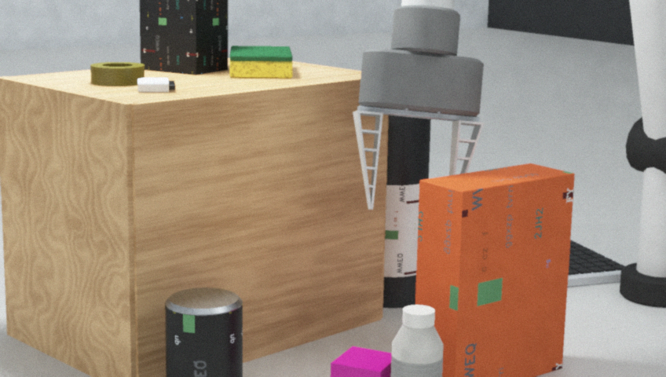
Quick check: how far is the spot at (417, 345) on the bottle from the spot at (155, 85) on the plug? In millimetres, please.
approximately 369 millimetres

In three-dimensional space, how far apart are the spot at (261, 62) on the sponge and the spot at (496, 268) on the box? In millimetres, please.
approximately 352 millimetres

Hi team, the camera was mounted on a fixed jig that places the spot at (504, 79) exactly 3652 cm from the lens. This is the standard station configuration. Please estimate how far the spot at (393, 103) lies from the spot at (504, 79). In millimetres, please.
approximately 2489 millimetres

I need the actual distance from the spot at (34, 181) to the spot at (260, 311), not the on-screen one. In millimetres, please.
approximately 276 millimetres

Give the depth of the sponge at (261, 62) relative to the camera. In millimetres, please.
approximately 1326 millimetres

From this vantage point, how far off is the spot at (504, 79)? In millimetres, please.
3652 cm can't be right. It looks like about 3652 millimetres.

